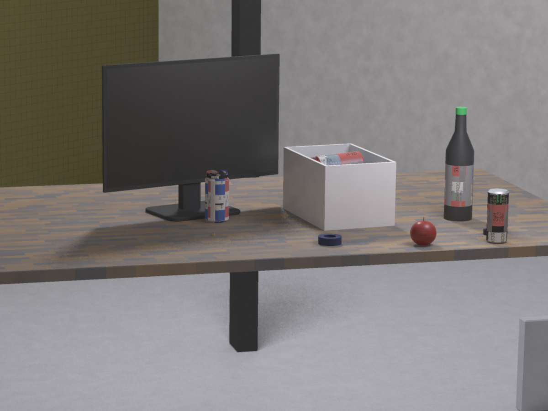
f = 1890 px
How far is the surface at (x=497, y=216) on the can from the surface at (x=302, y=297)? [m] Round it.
2.9 meters
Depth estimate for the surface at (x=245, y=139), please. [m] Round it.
5.1 meters
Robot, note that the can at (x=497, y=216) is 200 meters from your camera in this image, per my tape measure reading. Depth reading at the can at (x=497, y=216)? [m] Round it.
It looks closer to 4.7 meters, so I'd double-check that 200 meters.
